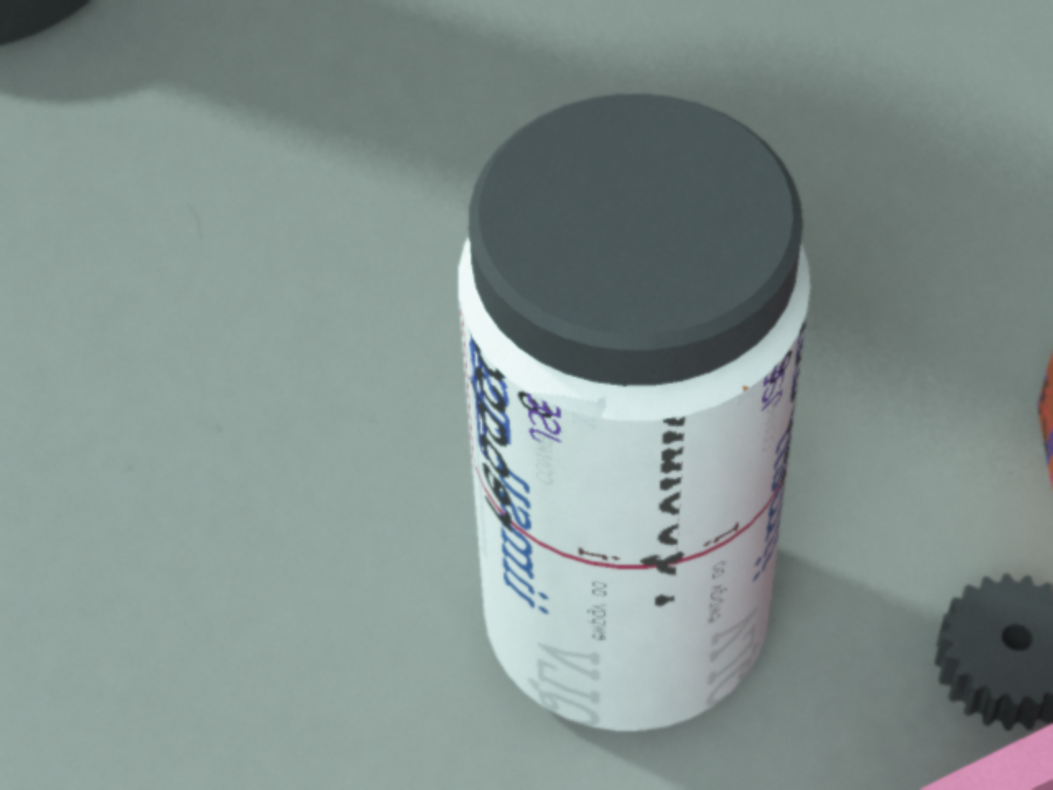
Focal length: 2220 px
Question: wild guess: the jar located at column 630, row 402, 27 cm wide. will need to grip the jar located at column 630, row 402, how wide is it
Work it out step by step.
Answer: Depth ≈ 43.9 cm
Edge pixels: (469, 412), (793, 412)
Size in the image = 793 − 469 = 324 px
Real size = depth × size in the image ÷ focal length = 43.9 × 324 ÷ 2220 = 6.4 cm
